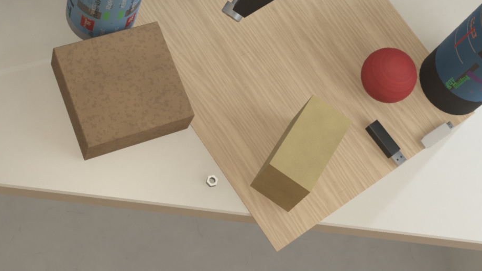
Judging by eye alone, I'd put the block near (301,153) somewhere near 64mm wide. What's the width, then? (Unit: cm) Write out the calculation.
Distance from the camera ≈ 80.5 cm
Edge pixels: (279, 139), (324, 168)
Span in pixels = √((324 - 279)² + (168 - 139)²) = 54 px
Focal length ≈ 890 px
Actual span = distance from the camera · span in pixels / focal length = 80.5 · 54 / 890 = 4.9 cm
